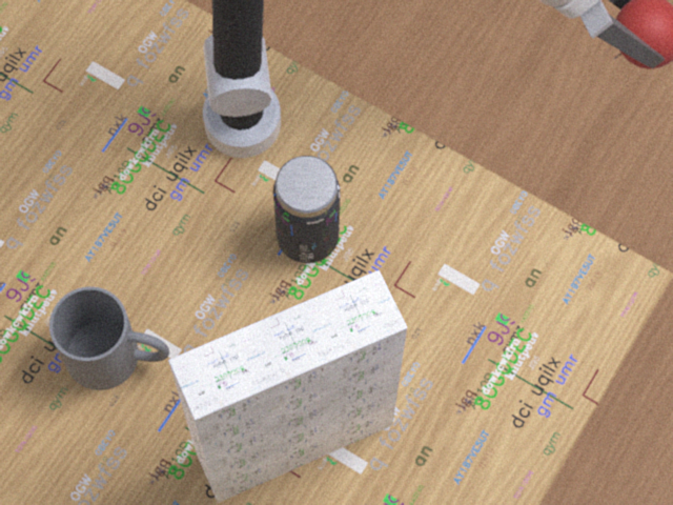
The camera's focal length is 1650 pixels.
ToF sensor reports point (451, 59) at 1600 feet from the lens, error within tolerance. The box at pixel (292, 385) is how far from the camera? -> 4.3 feet.
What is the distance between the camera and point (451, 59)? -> That 1600 feet doesn't fit this picture. I'd estimate 8.2 feet.
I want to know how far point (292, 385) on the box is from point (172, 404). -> 1 foot.
